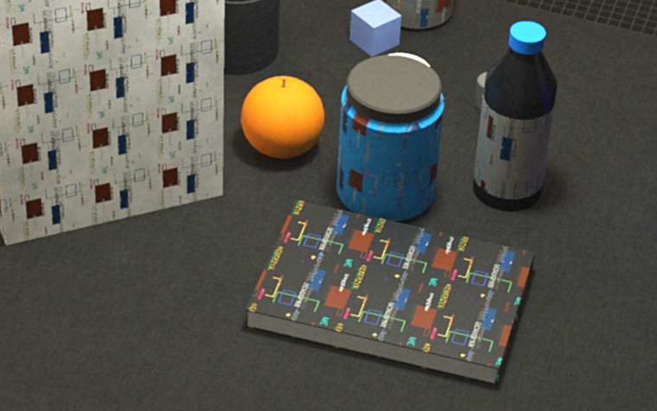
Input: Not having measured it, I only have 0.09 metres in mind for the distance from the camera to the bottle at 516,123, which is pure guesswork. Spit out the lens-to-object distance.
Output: around 1.72 metres
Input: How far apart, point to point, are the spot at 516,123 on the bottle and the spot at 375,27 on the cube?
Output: around 0.26 metres
